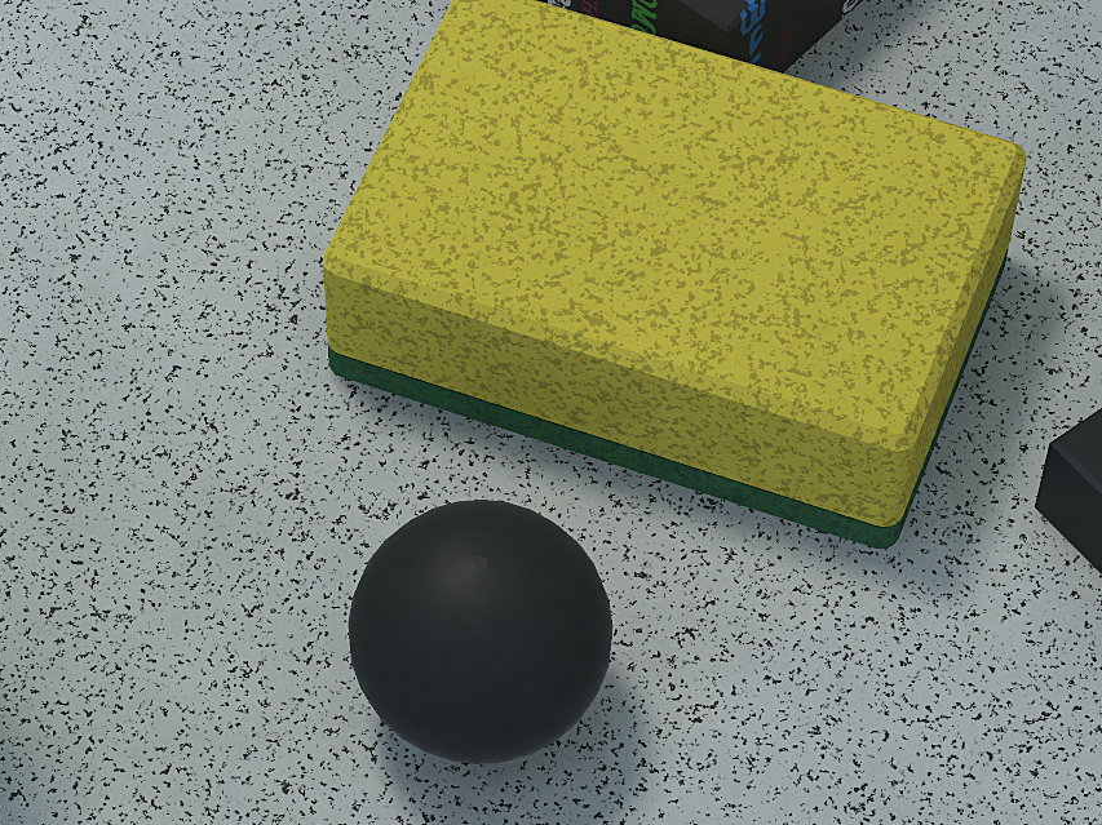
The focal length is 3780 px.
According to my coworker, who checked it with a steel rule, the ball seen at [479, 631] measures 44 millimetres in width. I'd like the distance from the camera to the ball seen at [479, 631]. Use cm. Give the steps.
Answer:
Real span: about 4.4 cm, as given
Edge pixels: (349, 631), (611, 631)
Apparent span = 611 - 349 = 262 px
Distance = focal length * real span / apparent span = 3780 * 4.4 / 262 = 63.5 cm
